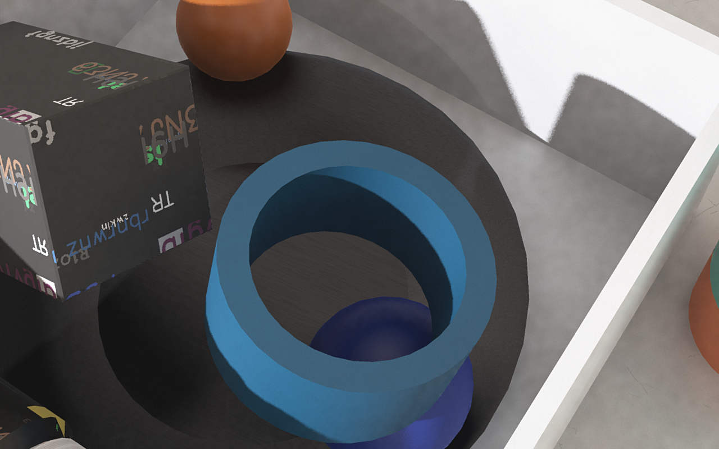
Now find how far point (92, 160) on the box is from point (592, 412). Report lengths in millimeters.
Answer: 246
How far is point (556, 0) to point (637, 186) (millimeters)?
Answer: 114
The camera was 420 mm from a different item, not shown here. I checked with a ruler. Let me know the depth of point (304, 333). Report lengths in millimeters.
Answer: 533
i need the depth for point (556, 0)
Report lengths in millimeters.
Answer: 494
